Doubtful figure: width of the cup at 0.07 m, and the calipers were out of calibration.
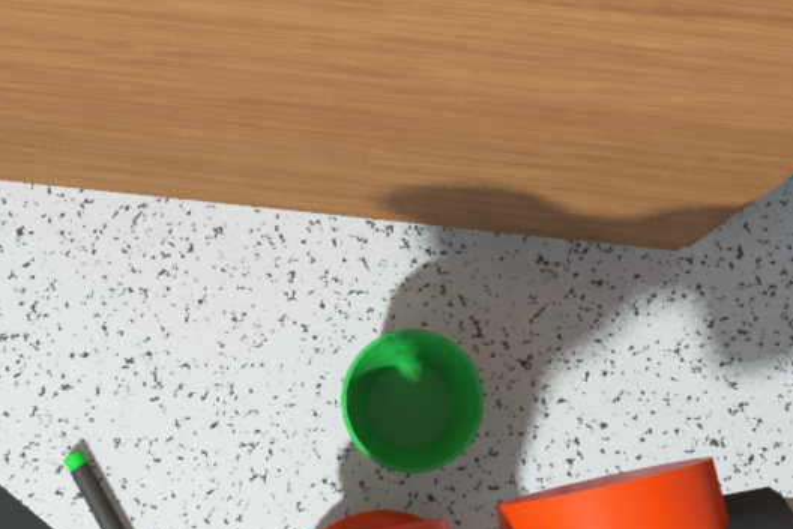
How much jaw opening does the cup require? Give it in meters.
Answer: I'd put it at 0.087 m.
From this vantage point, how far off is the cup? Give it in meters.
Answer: Depth: 0.938 m.
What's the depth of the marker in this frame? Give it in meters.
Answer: The depth is 0.917 m.
